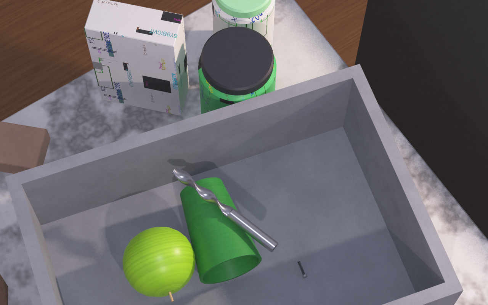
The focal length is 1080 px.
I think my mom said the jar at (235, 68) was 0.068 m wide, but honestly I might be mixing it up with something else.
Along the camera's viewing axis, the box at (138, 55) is 1.128 m out.
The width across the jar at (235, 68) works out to 0.081 m.
